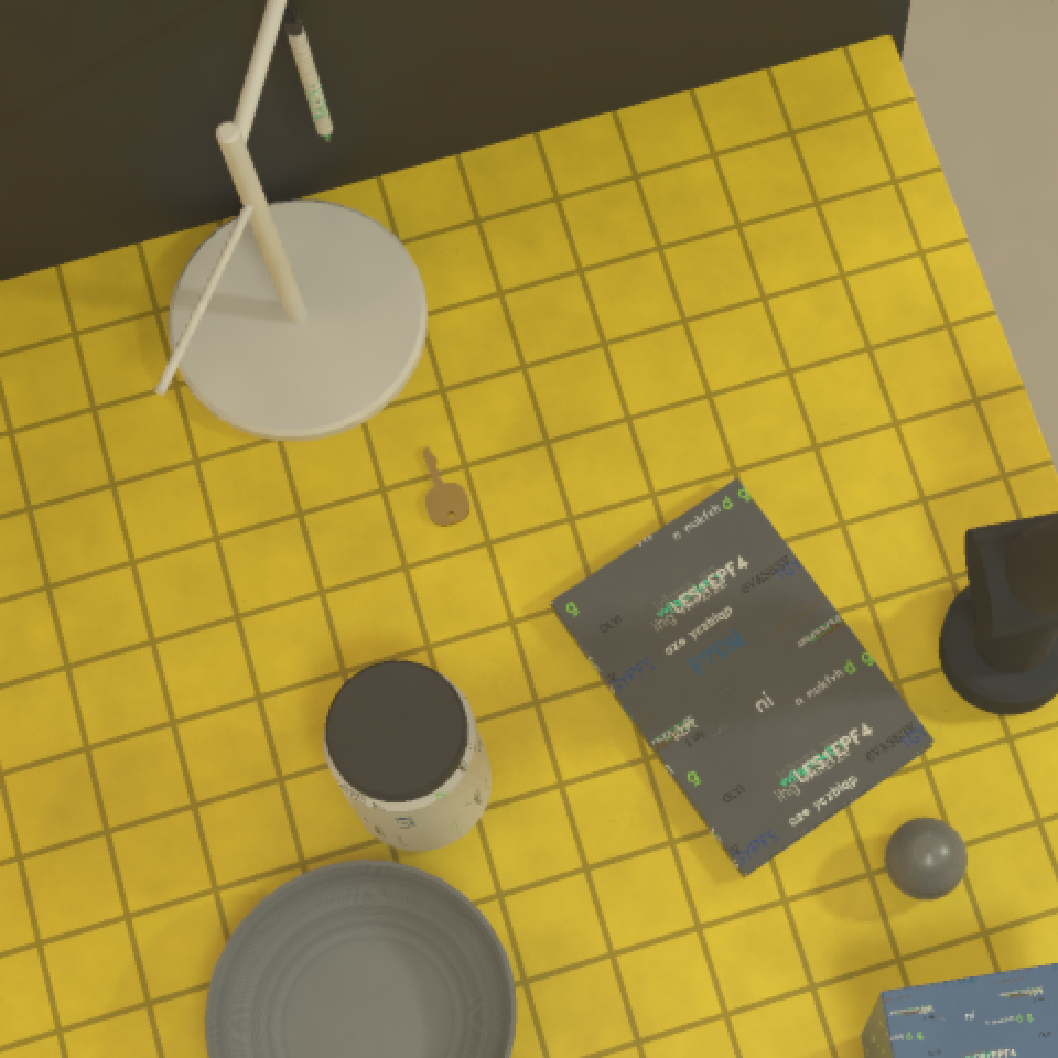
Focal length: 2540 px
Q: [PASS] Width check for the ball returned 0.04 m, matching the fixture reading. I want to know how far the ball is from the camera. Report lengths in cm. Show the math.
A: Real size ≈ 4.0 cm (your figure)
Endpoints: (884, 859), (966, 859)
Apparent size = 966 - 884 = 82 px
Distance = focal length * real size / apparent size = 2540 * 4.0 / 82 = 123.9 cm
